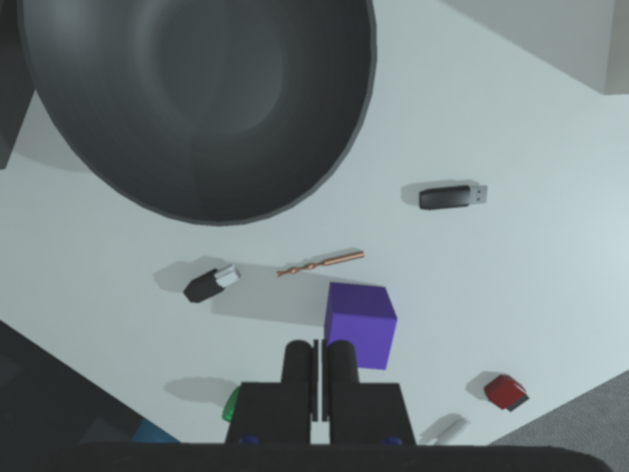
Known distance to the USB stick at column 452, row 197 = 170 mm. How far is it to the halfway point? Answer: 85 mm
